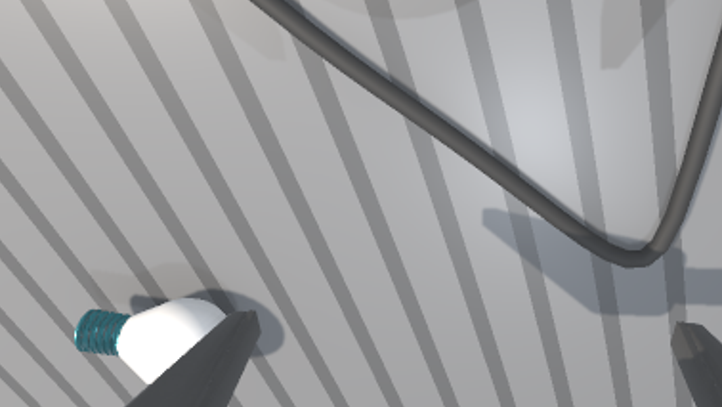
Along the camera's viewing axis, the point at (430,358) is 7.6 inches out.
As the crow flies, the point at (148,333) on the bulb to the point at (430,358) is 3.6 inches.
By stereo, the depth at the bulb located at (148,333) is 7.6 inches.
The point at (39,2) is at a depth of 6.5 inches.
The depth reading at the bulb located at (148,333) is 7.6 inches.
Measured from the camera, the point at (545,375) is 8.1 inches away.
